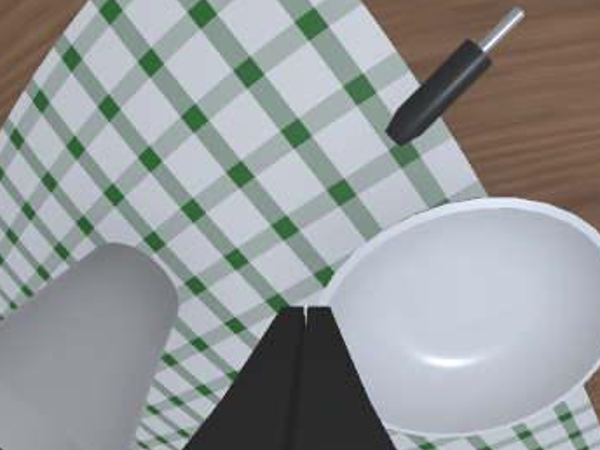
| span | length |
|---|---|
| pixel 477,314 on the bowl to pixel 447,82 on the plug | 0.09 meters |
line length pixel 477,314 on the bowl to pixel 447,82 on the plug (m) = 0.09
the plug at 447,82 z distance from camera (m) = 0.11
